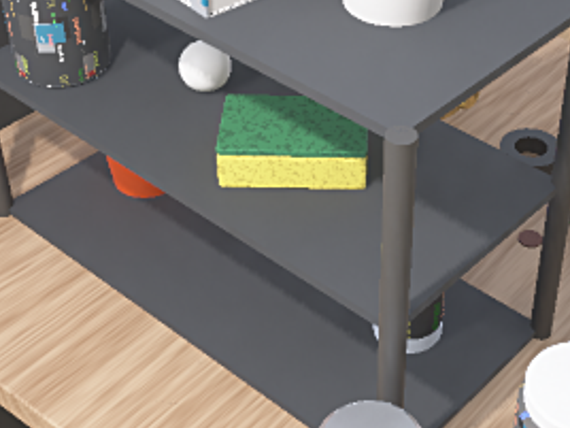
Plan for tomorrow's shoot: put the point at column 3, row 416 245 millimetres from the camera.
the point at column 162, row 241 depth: 998 millimetres
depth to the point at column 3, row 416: 1618 millimetres
